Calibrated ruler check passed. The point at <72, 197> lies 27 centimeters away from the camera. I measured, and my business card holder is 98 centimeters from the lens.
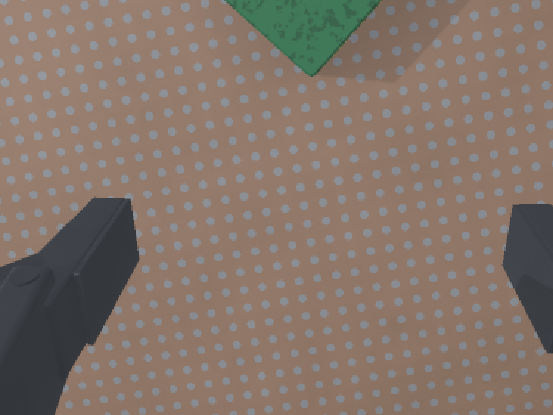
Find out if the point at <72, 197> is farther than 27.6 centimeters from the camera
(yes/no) No.
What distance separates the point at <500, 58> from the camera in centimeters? Around 23 centimeters.
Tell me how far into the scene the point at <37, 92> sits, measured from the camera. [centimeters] Around 25.7 centimeters.
